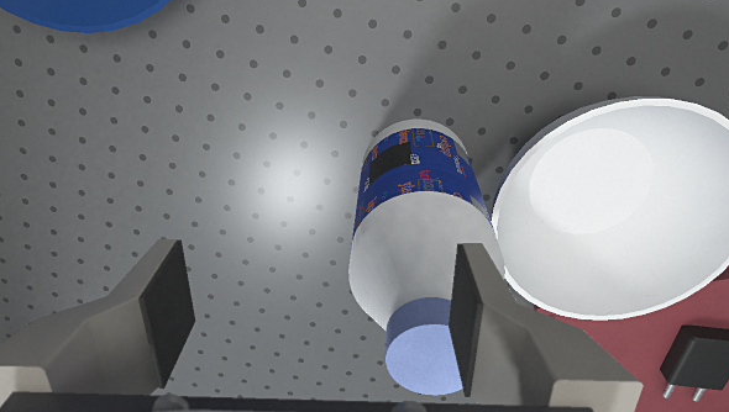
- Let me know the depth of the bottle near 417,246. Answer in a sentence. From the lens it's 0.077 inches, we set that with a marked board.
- 0.077 inches can't be right. It looks like about 7 inches.
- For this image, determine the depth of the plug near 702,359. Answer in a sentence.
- That's 12.6 inches.
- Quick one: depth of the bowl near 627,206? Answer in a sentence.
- Its depth is about 11.4 inches.
